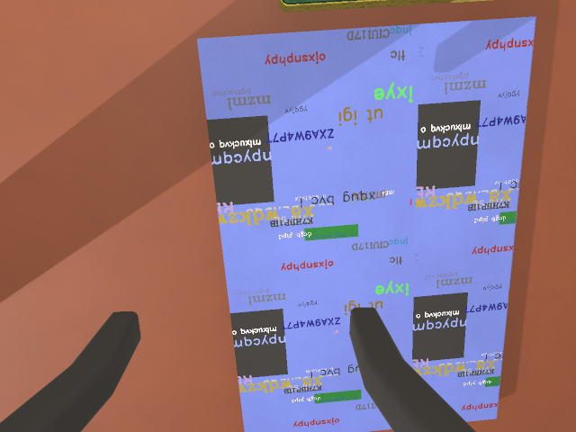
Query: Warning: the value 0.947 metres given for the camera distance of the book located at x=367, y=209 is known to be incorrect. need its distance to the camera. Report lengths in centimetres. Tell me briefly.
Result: 21.6 cm or so.
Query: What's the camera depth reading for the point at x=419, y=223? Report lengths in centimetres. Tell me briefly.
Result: Somewhere near 21.9 cm.
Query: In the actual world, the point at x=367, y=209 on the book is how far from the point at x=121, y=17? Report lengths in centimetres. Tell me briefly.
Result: Roughly 14.8 cm in a straight line.
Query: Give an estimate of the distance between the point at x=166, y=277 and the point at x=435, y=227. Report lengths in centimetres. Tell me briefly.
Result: Straight line: 14.7 cm.
